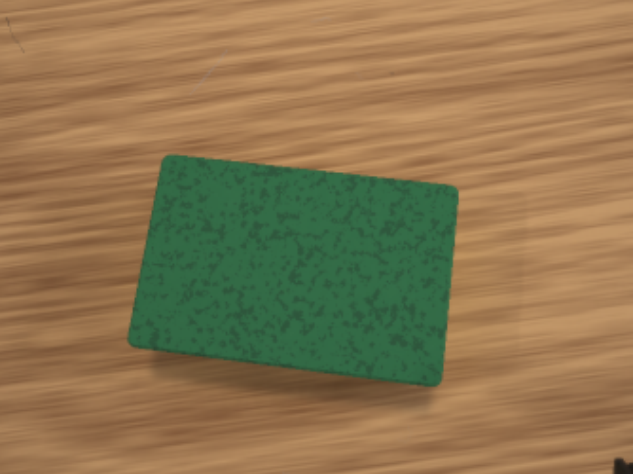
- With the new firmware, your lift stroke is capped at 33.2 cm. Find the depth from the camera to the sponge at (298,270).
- 19 cm
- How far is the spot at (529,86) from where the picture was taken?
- 22.9 cm
